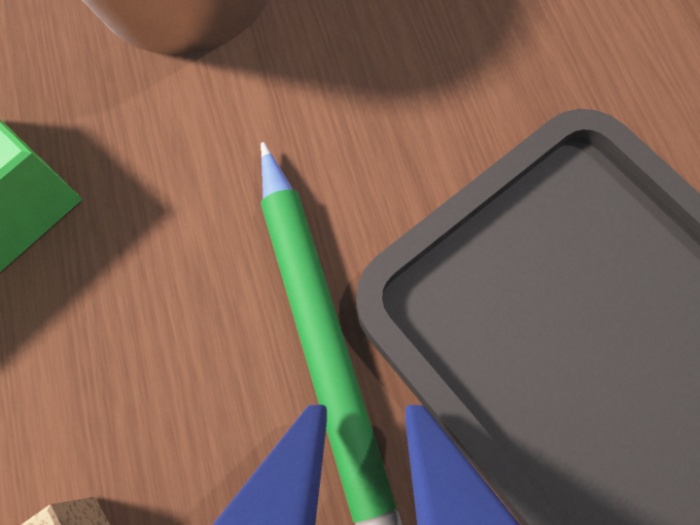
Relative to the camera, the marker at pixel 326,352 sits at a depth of 15.6 centimetres.
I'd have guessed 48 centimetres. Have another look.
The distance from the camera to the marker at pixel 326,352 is 15.6 centimetres.
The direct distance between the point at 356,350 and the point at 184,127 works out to 9 centimetres.
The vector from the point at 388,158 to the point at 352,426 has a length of 8.3 centimetres.
